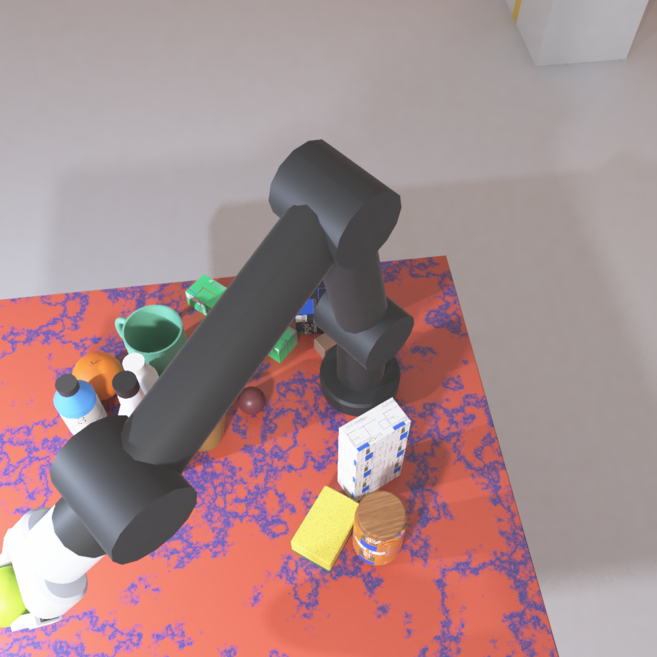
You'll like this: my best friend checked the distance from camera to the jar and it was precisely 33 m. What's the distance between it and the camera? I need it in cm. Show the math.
33 m can't be right, so I'll go by the picture.
Actual span ≈ 6.5 cm
Endpoints: (353, 523), (404, 532)
Apparent span = √((404 - 353)² + (532 - 523)²) = 52 px
Focal length ≈ 730 px
Depth = focal length · actual span / apparent span = 730 · 6.5 / 52 = 91.2 cm
